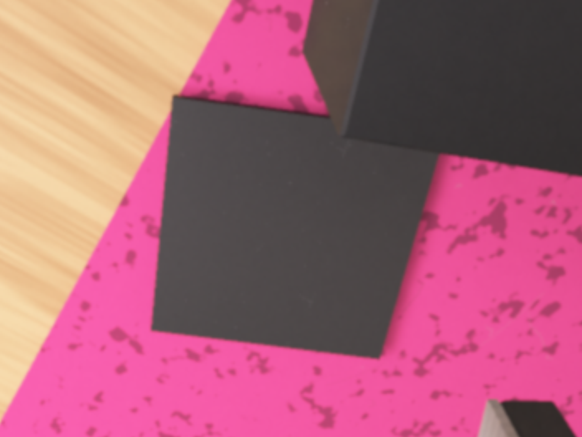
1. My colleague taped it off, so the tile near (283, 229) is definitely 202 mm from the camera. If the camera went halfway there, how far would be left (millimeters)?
101 mm
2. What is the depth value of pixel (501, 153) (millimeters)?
114 mm
